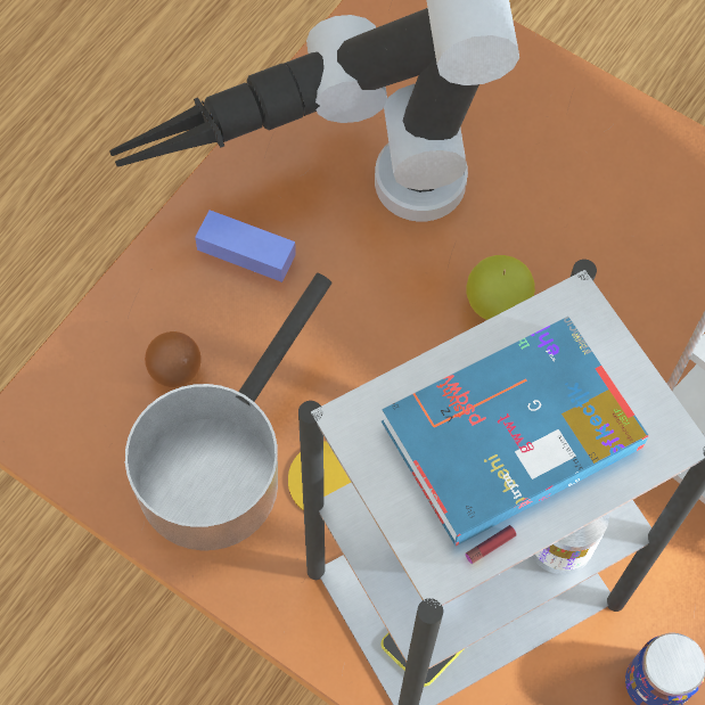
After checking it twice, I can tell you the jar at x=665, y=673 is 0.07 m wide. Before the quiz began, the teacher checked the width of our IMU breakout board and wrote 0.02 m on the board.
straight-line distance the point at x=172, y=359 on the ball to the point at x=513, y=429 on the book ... 0.64 m
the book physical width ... 0.13 m
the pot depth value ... 1.83 m
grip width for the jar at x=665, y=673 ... 0.07 m
